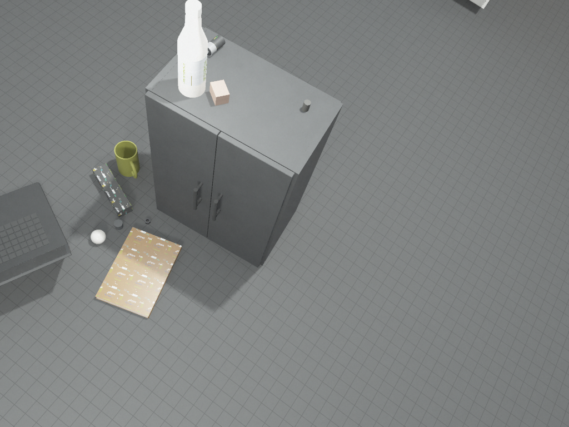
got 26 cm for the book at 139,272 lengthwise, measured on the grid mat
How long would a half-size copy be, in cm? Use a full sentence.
That would be 13 cm.
